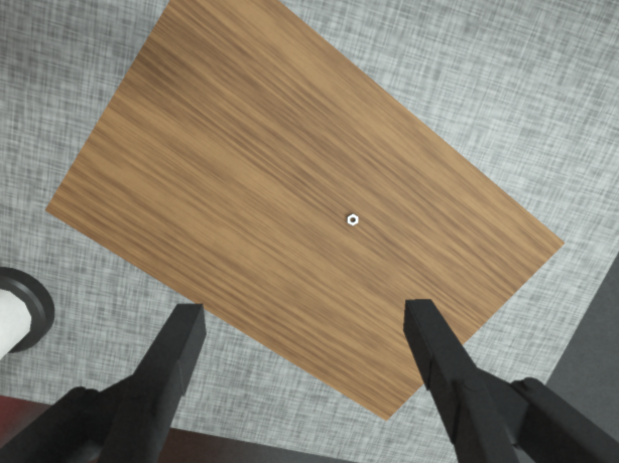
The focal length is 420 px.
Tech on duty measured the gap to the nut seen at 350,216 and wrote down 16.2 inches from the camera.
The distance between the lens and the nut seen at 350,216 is 16.2 inches.
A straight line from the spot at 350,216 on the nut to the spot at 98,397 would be 12.7 inches long.
